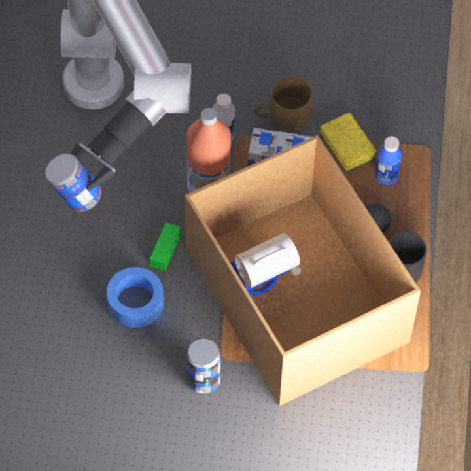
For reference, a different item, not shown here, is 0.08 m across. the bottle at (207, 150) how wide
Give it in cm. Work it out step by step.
Depth ≈ 385.3 cm
Edge pixels: (187, 150), (230, 150)
Apparent span = 230 − 187 = 43 px
Focal length ≈ 1930 px
Physical span = depth × apparent span ÷ focal length = 385.3 × 43 ÷ 1930 = 8.6 cm
